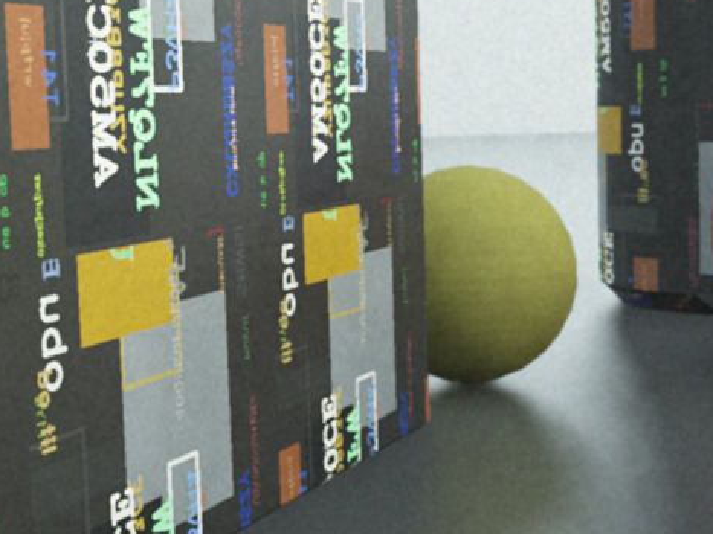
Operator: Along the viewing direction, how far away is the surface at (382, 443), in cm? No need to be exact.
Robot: 25
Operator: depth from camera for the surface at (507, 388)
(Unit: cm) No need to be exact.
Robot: 30
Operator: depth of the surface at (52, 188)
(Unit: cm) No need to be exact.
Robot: 16
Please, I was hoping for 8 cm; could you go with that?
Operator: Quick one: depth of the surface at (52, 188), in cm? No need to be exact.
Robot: 16
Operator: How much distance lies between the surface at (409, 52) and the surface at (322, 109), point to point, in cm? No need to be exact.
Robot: 4
